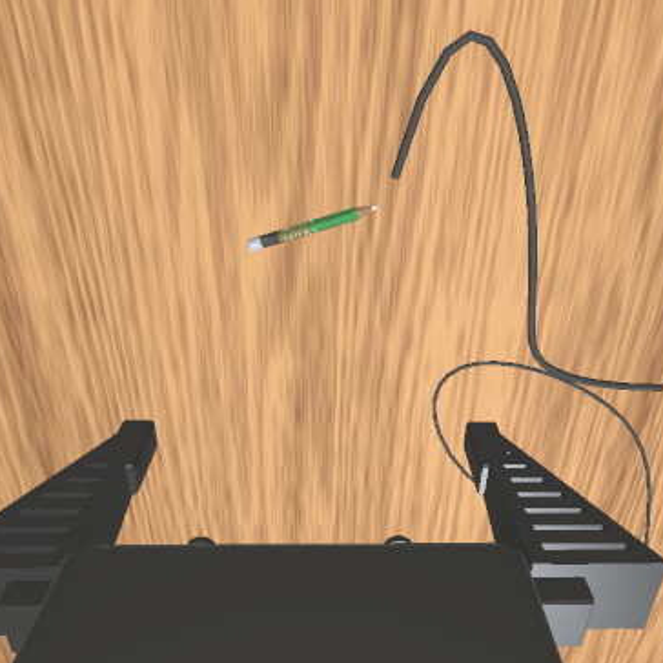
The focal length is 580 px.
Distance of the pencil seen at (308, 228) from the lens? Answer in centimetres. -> 38.9
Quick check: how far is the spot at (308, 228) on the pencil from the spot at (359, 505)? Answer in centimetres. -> 27
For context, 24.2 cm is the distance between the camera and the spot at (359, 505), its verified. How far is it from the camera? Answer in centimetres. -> 24.2
